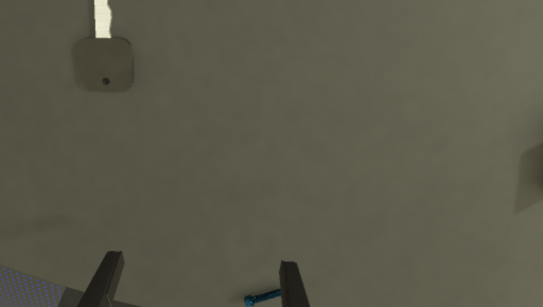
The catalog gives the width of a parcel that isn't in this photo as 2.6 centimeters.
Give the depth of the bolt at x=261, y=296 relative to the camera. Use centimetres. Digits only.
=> 24.9
